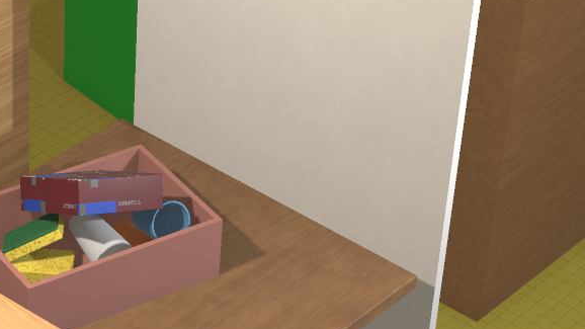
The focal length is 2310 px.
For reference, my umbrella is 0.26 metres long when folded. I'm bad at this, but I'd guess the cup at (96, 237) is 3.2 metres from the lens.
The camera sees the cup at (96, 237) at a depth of 3.9 metres.
